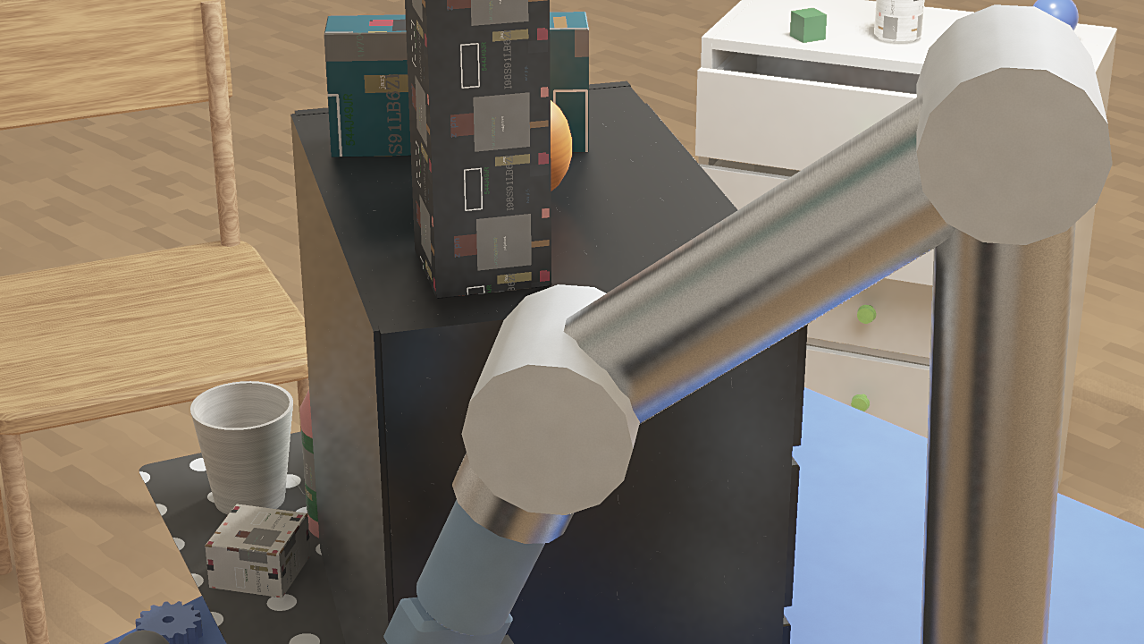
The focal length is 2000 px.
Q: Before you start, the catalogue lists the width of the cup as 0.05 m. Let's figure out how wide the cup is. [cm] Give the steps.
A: Real size = 5.0 cm (from the question)
No estimate is needed, so the answer is 5.0 cm.
